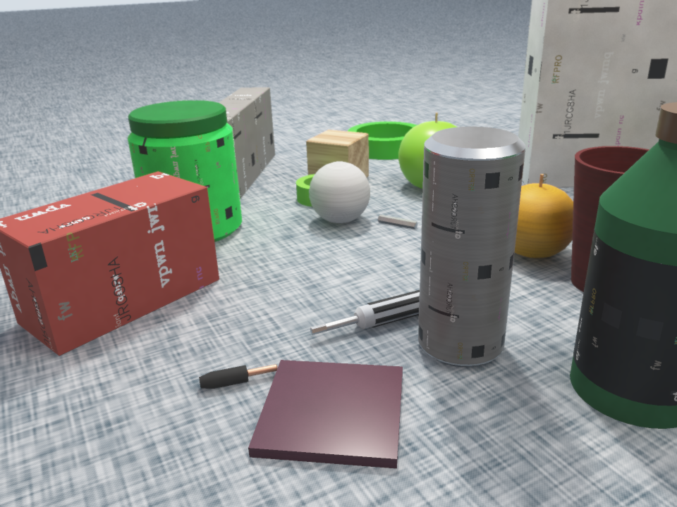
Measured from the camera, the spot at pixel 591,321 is 311 mm away.
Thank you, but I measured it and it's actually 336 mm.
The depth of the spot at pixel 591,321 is 336 mm.
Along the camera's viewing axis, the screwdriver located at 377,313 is 424 mm out.
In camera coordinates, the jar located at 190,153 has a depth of 525 mm.
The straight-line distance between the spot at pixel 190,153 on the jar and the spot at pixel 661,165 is 372 mm.
